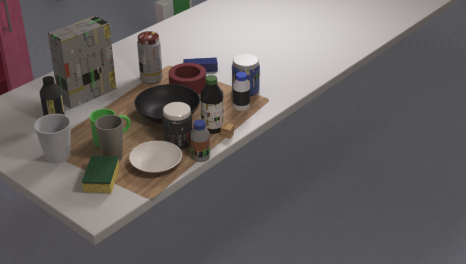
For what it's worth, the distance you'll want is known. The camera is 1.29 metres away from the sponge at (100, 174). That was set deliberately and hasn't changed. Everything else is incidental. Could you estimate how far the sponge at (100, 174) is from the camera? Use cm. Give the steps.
Depth = 129.0 cm (given)
So the depth is 129.0 cm.
